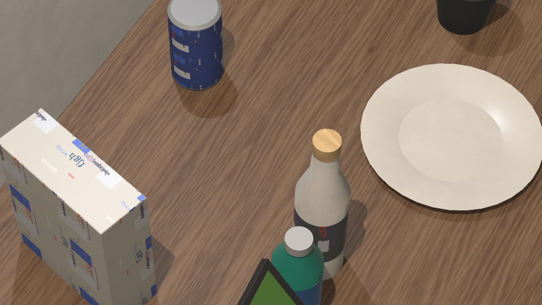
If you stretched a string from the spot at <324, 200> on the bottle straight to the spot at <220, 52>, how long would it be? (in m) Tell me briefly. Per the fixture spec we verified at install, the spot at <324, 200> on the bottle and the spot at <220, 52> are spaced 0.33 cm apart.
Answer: Roughly 0.33 m. The 0.33 cm figure must have the wrong number or unit.
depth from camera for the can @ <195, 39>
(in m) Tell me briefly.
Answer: The can @ <195, 39> sits about 1.62 m away.
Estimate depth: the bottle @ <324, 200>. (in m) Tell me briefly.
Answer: Looks like 1.42 m.
